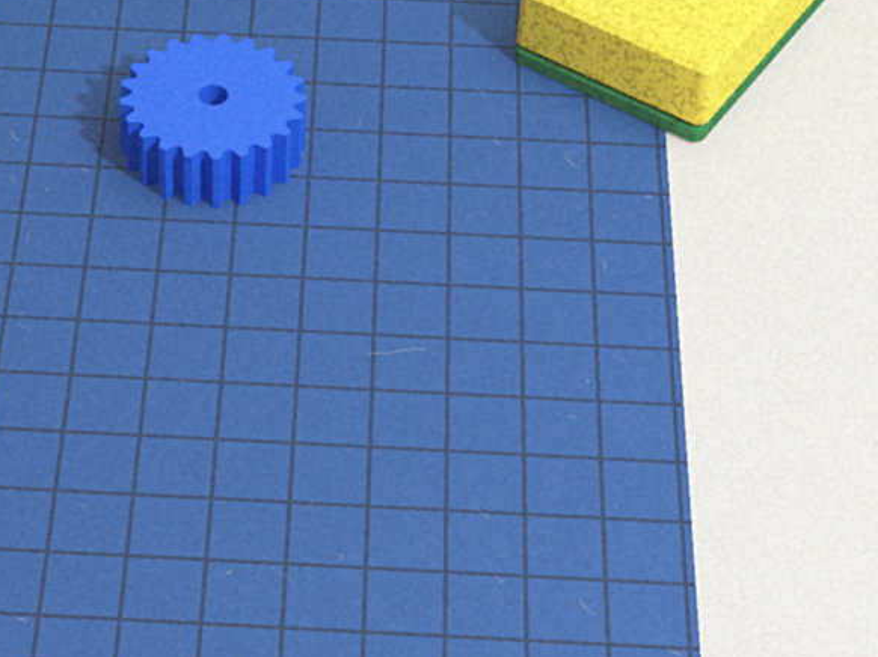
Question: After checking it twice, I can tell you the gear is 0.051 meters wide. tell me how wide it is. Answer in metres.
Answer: 0.051

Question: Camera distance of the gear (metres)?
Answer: 0.783

